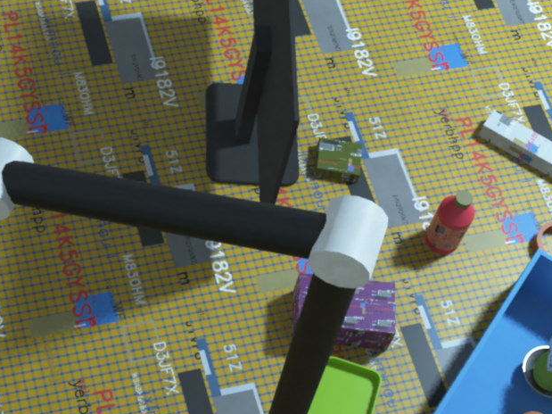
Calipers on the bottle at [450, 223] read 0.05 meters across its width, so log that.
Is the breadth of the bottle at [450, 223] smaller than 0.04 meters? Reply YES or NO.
NO
